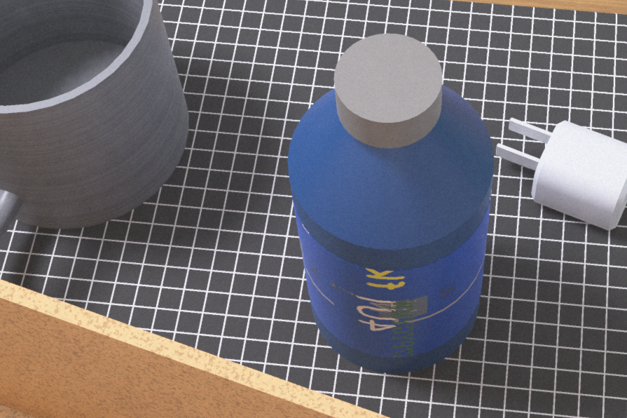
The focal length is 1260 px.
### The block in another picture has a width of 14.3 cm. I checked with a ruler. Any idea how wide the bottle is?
6 cm

